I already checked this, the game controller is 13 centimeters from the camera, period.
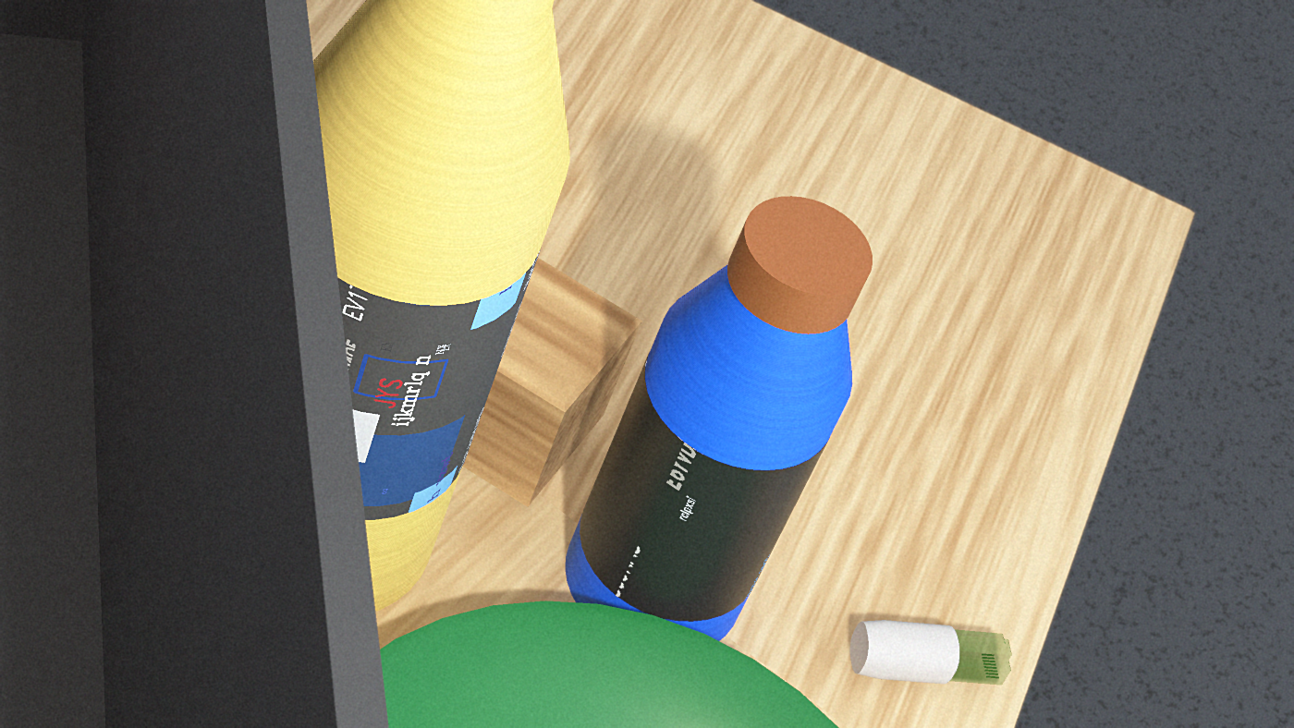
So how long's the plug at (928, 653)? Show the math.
Depth ≈ 68.3 cm
Edges: (850, 647), (1008, 659)
Span in the image = √((1008 - 850)² + (659 - 647)²) = 158 px
Focal length ≈ 2680 px
Real span = depth × span in the image / focal length = 68.3 × 158 / 2680 = 4.0 cm
